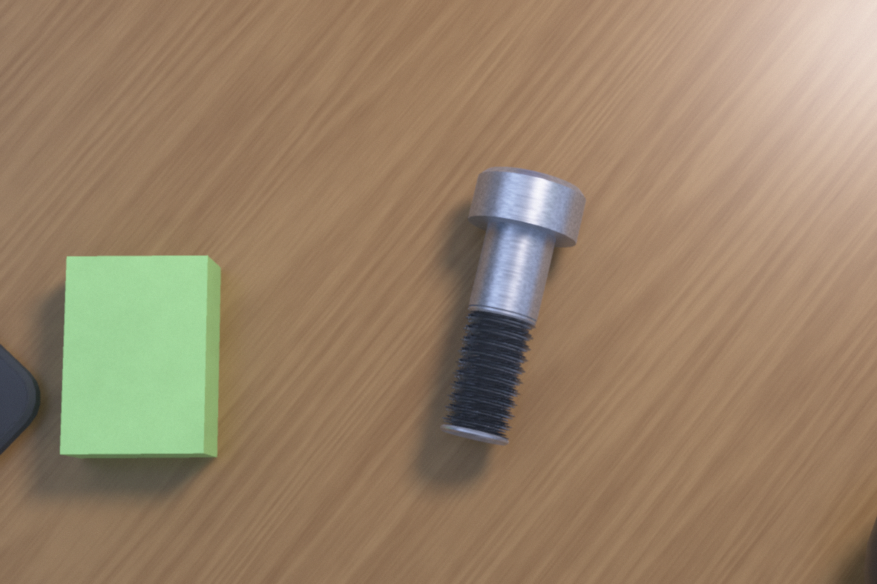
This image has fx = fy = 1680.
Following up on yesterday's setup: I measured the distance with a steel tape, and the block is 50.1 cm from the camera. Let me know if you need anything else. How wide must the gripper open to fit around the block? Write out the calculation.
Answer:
Depth = 50.1 cm, as given
Edges: (63, 355), (218, 358)
Span in the image = sqrt((218 - 63)^2 + (358 - 355)^2) = 155 px
Physical span = depth * span in the image / focal length = 50.1 * 155 / 1680 = 4.6 cm
